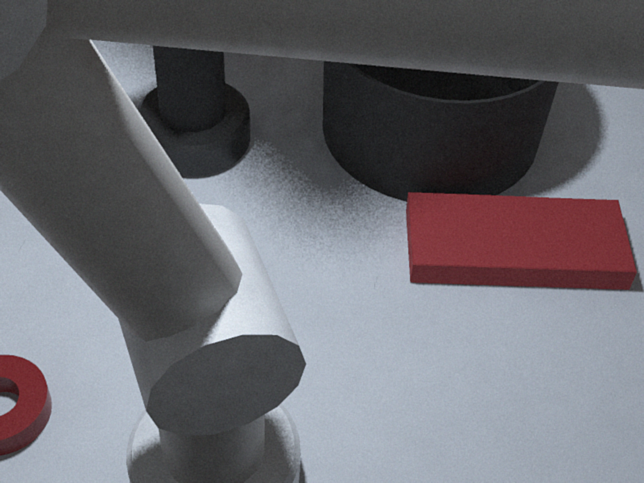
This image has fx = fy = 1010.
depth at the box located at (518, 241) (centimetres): 78.5
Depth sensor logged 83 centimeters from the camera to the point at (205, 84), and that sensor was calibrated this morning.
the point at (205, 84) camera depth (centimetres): 83
